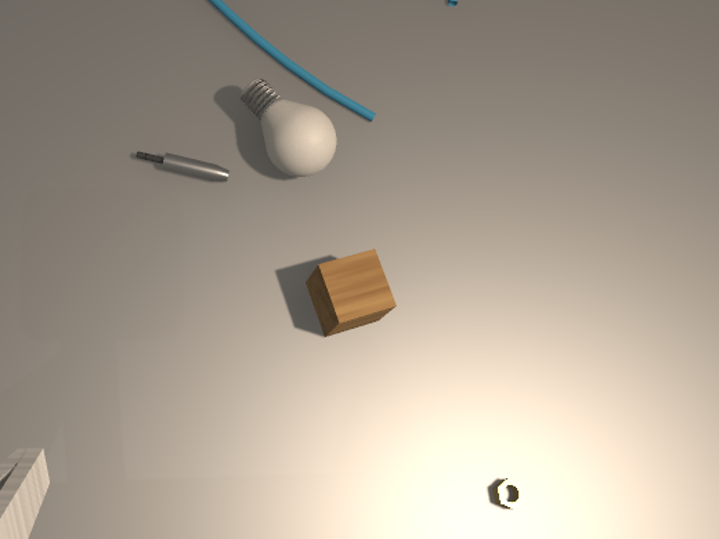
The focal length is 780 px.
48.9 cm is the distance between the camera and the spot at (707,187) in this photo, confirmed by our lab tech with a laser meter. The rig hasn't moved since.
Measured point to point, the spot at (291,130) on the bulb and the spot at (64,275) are 13.1 cm apart.
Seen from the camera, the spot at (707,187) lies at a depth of 48.9 cm.
